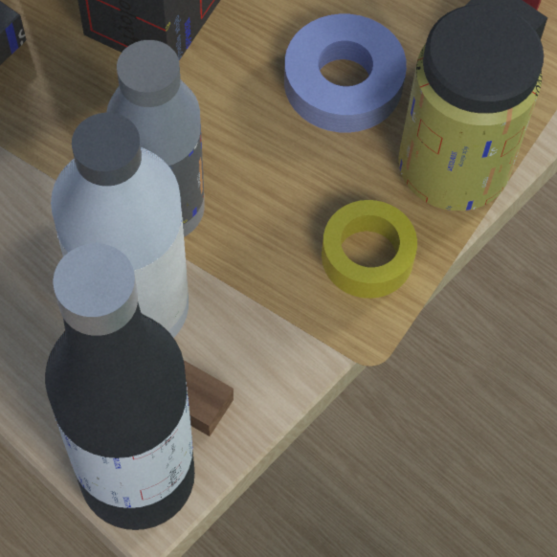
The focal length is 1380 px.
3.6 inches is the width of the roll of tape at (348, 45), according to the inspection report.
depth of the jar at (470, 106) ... 35.4 inches
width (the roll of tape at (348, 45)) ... 3.6 inches
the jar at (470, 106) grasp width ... 3.2 inches
